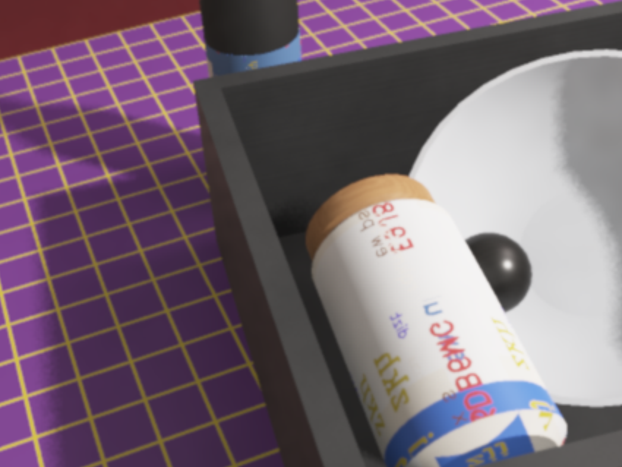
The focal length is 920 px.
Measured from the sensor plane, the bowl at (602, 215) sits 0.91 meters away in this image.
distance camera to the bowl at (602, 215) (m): 0.91
